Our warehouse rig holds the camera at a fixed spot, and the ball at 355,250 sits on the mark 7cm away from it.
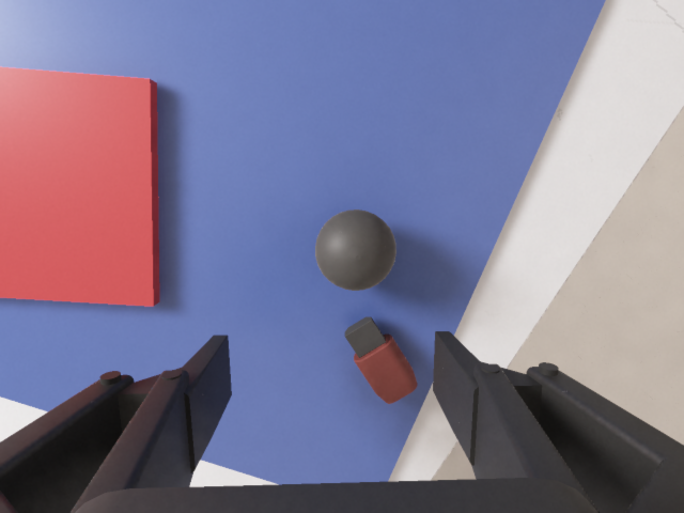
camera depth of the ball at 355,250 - 7cm
